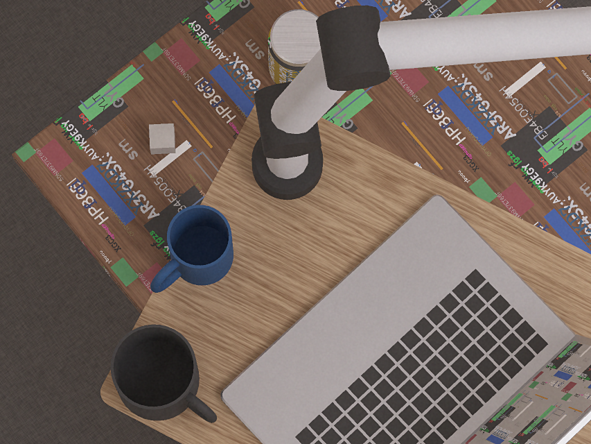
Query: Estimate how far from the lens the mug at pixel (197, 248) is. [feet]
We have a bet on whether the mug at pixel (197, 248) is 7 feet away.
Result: About 8.8 feet
